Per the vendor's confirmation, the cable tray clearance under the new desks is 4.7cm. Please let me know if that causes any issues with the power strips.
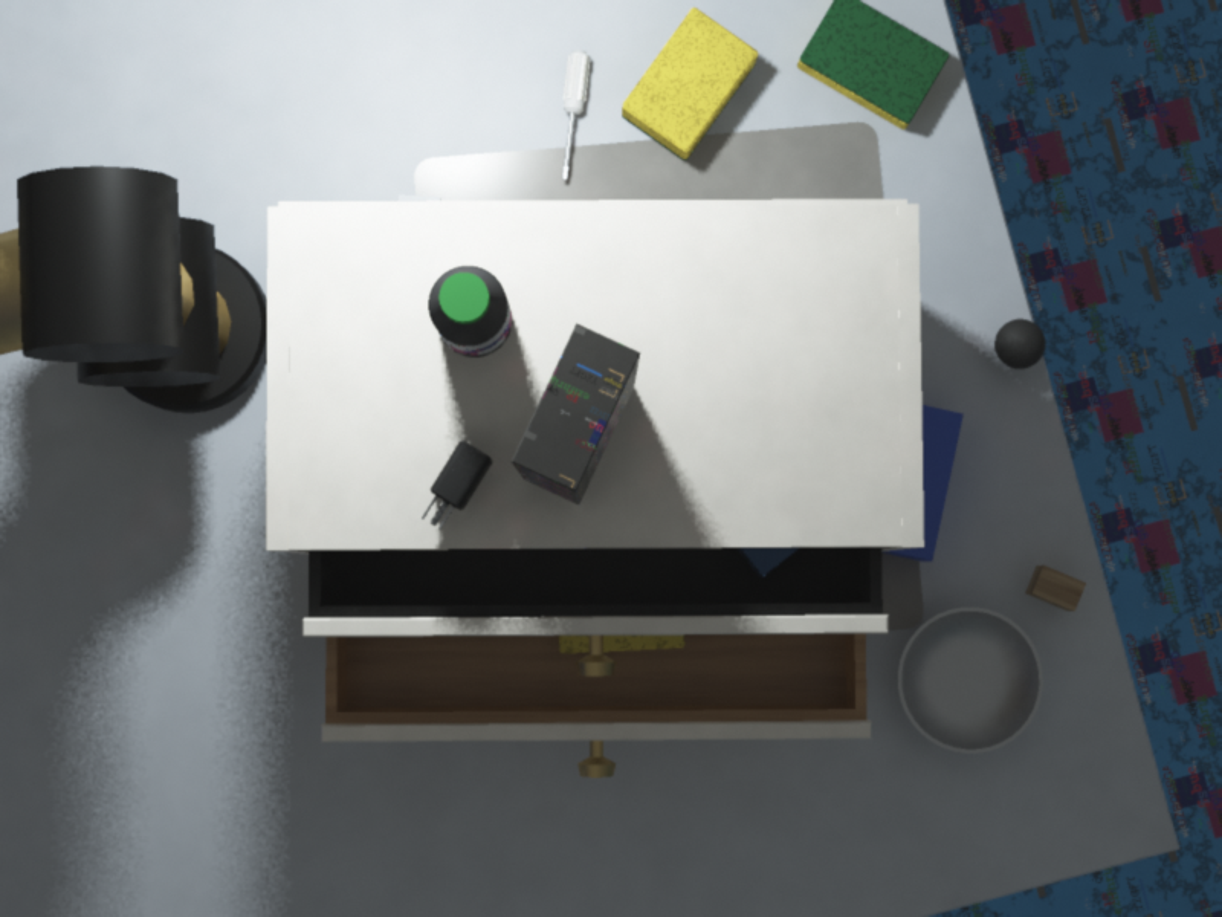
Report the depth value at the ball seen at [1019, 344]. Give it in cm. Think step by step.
Real size: about 3.9 cm
Endpoints: (995, 344), (1045, 344)
Size in the image = 1045 - 995 = 50 px
Focal length: about 2000 px
Depth = focal length * real size / size in the image = 2000 * 3.9 / 50 = 156.0 cm
